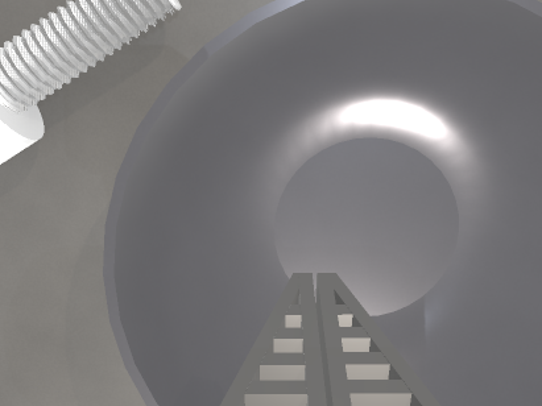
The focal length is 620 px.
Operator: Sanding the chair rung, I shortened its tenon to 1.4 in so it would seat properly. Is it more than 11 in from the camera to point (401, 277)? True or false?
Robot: false
